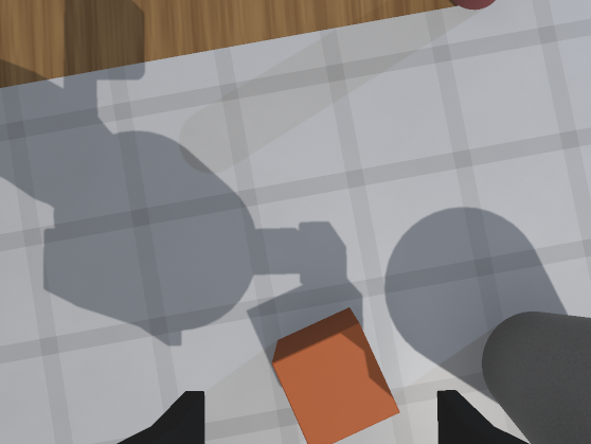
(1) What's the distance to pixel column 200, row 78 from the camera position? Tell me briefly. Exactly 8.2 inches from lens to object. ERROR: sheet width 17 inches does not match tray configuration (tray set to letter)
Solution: That's 8.2 inches.
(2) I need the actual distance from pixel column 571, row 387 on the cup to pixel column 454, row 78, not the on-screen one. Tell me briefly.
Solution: Straight line: 5.7 inches.
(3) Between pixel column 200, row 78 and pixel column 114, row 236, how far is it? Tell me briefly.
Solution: 3.5 inches
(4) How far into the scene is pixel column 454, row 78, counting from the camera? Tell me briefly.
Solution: The depth is 8.1 inches.
